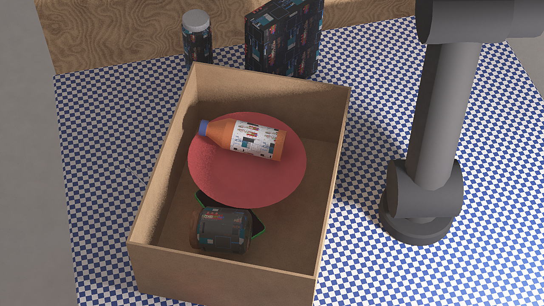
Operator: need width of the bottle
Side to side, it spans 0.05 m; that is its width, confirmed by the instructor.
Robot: 0.05 m
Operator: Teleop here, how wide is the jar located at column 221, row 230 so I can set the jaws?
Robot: 0.07 m
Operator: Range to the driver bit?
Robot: 1.31 m
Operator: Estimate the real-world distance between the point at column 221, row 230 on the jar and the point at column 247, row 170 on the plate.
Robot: 0.13 m
